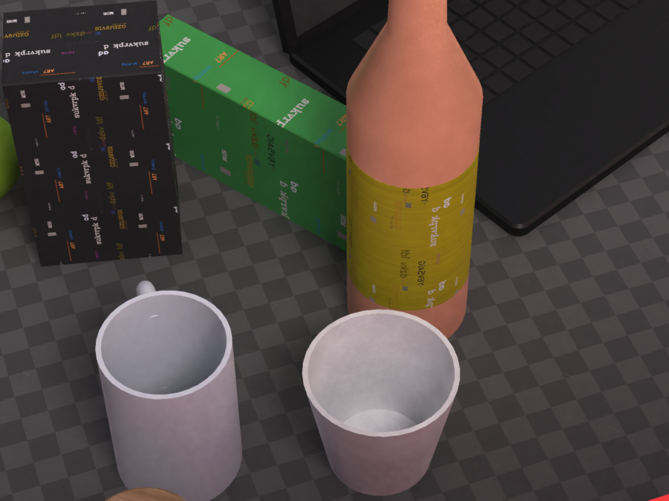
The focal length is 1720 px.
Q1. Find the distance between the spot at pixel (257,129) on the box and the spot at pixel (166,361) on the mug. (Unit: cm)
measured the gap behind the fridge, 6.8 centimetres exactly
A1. 17.4 centimetres

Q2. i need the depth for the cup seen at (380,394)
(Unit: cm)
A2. 103.3 centimetres

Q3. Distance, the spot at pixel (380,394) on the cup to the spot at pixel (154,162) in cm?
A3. 19.9 centimetres

